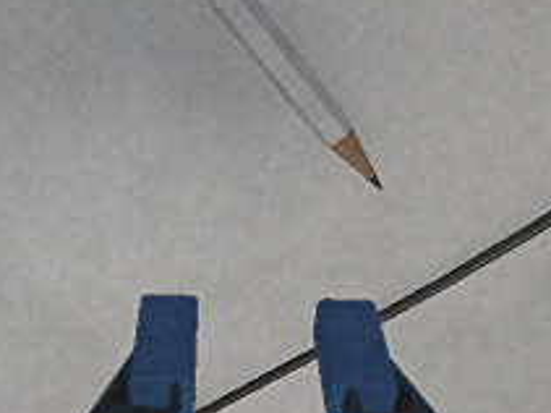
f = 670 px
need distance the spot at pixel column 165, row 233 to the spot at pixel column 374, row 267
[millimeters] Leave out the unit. 61
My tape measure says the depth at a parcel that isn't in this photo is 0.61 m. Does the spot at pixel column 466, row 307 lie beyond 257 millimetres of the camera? No
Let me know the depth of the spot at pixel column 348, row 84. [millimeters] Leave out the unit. 165
